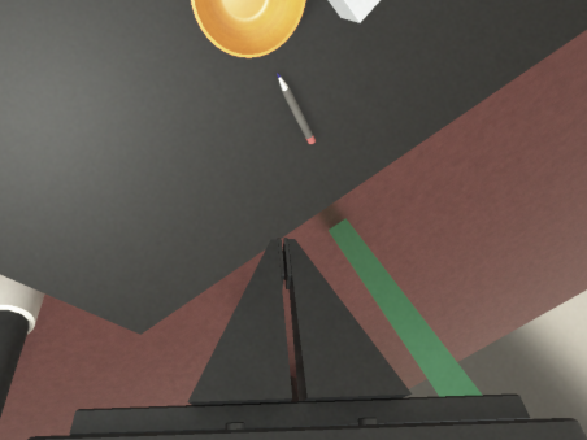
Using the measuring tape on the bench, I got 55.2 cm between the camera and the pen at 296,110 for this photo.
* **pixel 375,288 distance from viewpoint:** 206.9 cm
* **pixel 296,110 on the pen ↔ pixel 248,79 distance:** 10.2 cm
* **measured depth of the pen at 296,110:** 55.2 cm
